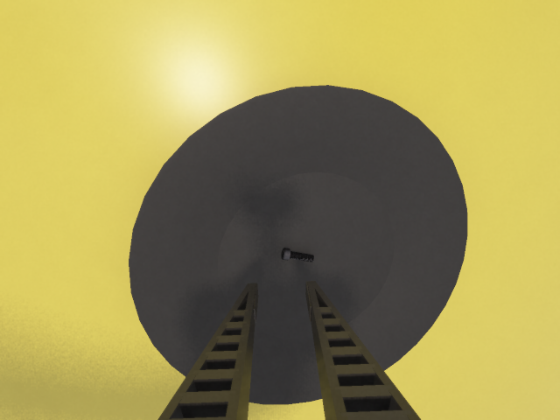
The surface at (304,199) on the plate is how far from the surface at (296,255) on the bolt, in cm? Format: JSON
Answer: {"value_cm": 4.4}
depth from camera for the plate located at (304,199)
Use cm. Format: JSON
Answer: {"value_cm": 18.3}
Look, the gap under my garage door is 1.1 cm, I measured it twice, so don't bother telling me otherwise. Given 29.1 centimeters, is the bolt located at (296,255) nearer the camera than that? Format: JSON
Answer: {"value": true}
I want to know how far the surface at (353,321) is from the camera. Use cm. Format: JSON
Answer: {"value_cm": 22.4}
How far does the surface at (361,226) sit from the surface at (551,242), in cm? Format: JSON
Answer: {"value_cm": 21.9}
